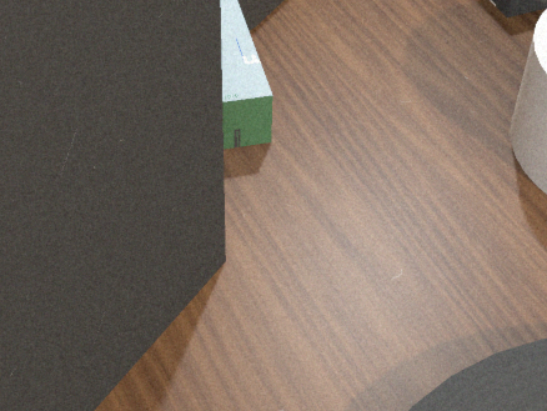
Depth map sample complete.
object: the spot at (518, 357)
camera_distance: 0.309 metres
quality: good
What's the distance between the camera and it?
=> 0.309 metres
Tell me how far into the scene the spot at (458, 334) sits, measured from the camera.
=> 0.335 metres
